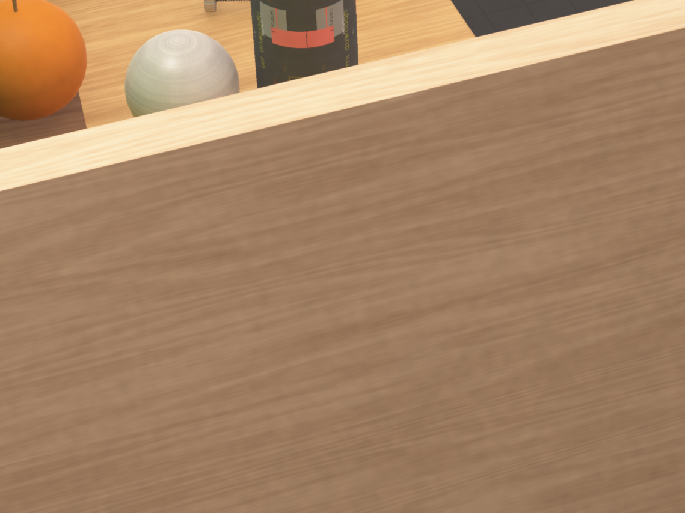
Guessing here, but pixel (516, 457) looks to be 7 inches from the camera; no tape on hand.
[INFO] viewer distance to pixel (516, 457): 33 inches
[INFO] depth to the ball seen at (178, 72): 50 inches
